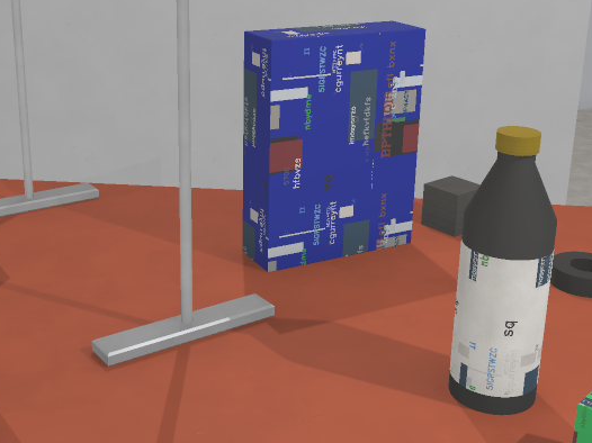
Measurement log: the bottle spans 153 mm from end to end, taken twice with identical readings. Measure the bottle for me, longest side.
153 mm.
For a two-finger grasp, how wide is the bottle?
46 mm wide.
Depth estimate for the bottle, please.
The depth is 459 mm.
